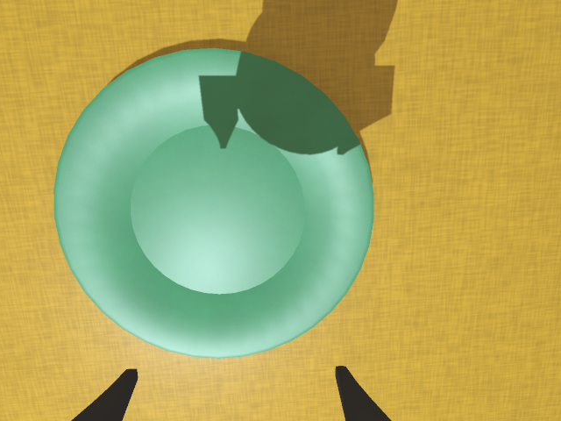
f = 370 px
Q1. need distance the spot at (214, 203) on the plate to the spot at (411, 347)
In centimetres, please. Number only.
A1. 21.5

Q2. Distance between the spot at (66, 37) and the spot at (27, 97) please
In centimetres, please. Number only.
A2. 5.2

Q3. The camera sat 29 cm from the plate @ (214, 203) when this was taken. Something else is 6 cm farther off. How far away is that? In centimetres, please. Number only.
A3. 35

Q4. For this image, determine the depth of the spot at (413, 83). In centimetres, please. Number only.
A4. 28.4

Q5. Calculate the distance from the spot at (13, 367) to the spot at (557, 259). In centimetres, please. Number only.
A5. 47.7

